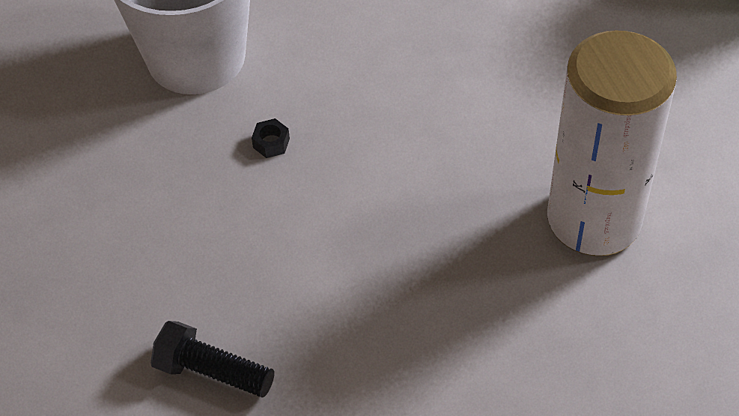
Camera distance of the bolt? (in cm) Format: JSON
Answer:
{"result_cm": 71.4}
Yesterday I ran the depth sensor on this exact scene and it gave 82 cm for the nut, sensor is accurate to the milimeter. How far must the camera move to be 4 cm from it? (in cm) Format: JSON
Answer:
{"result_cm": 78}
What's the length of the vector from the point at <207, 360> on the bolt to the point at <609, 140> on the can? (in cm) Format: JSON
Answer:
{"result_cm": 23.2}
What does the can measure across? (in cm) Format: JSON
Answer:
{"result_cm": 5.1}
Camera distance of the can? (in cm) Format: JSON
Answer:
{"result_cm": 68.4}
